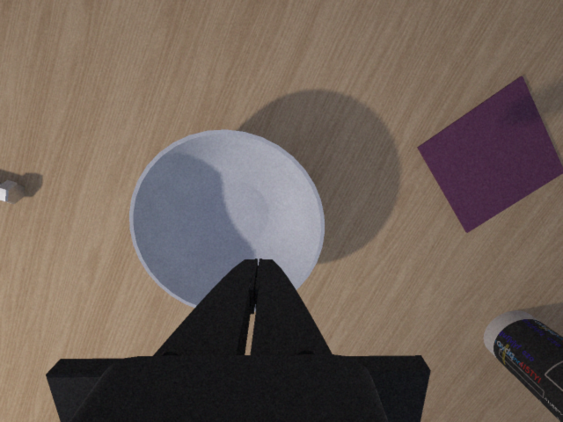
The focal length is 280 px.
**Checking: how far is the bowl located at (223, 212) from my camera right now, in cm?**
26.7

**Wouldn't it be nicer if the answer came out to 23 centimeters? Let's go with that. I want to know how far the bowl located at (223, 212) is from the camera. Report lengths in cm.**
26.7

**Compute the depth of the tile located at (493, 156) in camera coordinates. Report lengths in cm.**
26

